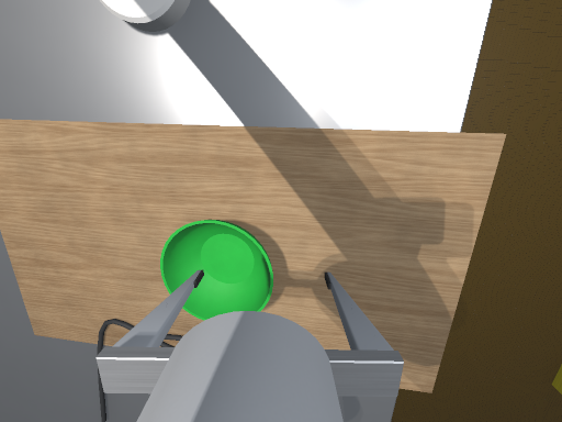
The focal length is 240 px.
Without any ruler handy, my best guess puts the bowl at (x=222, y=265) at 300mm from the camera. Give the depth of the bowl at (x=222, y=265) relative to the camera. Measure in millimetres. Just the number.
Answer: 291
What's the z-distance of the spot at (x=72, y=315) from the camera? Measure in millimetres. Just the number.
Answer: 353
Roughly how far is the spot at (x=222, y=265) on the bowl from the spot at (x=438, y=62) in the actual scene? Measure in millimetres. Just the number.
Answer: 292
